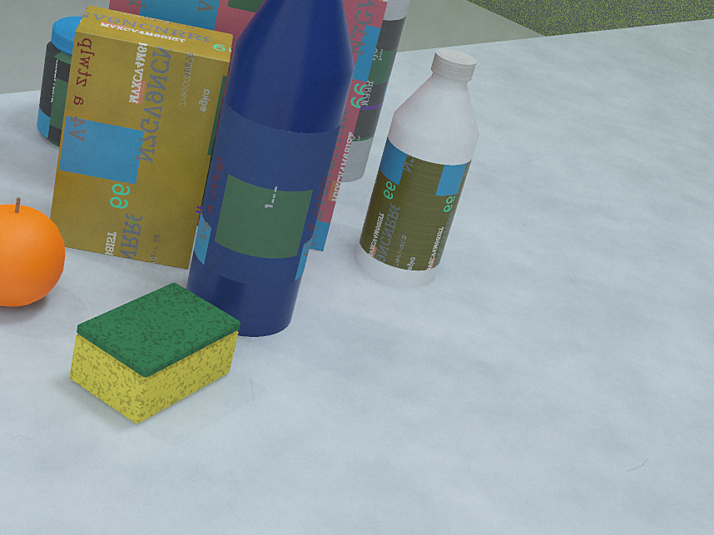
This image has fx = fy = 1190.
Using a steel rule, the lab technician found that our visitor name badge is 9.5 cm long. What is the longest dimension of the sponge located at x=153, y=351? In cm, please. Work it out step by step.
Depth ≈ 71.5 cm
Opposite edges: (84, 387), (222, 310)
Span in pixels = sqrt((222 - 84)^2 + (387 - 310)^2) = 158 px
Real span = depth * span in pixels / focal length = 71.5 * 158 / 1190 = 9.5 cm
